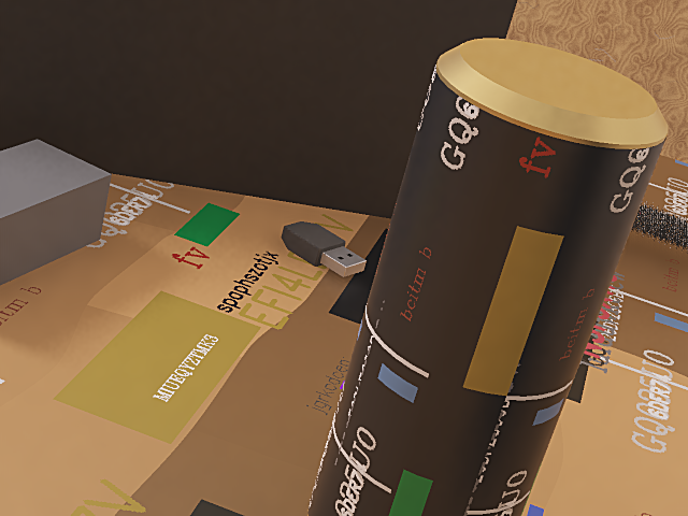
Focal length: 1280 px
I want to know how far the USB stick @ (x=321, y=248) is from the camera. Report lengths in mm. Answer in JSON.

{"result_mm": 469}

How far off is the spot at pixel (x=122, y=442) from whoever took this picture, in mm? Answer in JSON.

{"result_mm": 351}

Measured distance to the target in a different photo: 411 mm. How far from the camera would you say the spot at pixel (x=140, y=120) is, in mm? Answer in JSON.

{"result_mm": 491}

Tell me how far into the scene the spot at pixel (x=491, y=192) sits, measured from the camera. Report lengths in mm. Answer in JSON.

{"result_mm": 269}

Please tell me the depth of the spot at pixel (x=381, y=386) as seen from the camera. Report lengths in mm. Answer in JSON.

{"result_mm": 299}

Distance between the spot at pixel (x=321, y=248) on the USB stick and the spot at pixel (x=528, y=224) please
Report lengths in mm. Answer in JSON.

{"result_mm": 205}

